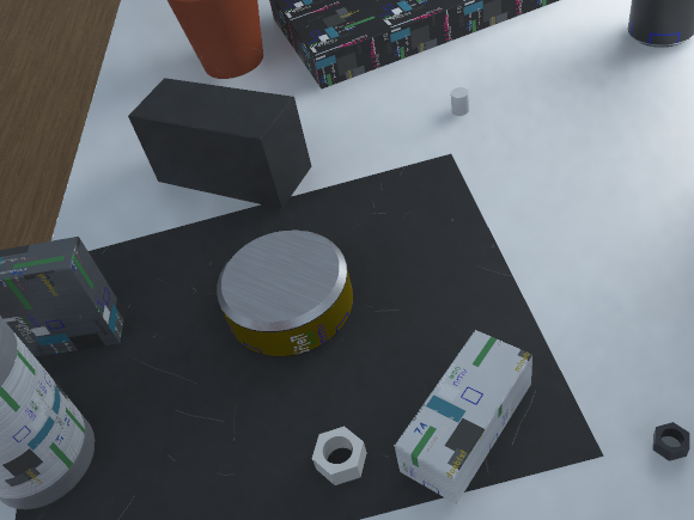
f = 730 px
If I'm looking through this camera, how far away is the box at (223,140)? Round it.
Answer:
53 centimeters
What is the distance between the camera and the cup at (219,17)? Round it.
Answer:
64 centimeters
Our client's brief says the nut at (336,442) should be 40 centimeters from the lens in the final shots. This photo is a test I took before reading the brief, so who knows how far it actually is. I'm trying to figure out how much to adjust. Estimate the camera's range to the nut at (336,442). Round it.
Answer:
41 centimeters
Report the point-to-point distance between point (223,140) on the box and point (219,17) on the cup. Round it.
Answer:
17 centimeters
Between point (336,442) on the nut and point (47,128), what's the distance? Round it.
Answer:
221 centimeters
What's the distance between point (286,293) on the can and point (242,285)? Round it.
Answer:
3 centimeters
